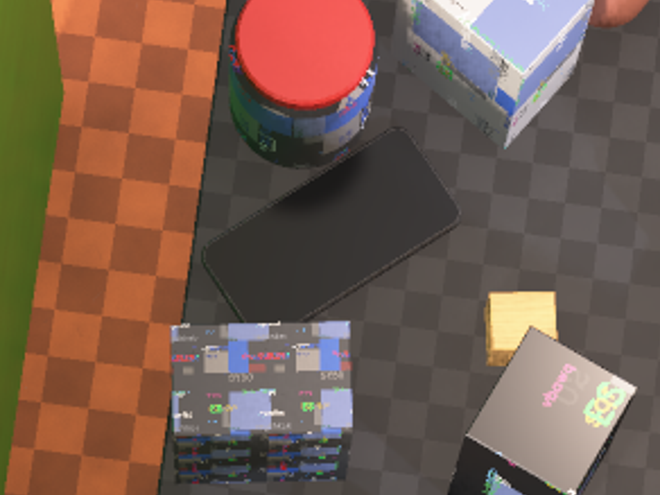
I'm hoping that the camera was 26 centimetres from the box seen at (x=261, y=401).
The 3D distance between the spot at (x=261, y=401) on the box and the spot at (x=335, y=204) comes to 21 centimetres.
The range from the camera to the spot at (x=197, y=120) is 317 centimetres.
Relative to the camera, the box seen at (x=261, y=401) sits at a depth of 233 centimetres.
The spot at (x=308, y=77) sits 238 centimetres from the camera.
